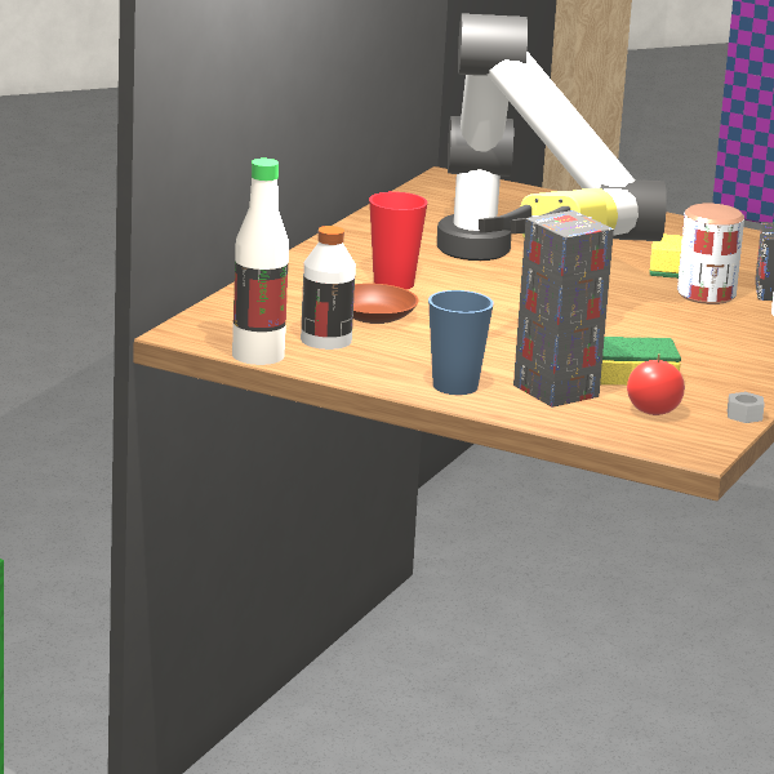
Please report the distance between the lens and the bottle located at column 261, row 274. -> roughly 10 feet
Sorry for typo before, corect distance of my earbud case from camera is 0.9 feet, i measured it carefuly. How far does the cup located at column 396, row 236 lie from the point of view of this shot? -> roughly 10.8 feet
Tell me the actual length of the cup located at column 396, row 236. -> roughly 0.4 feet
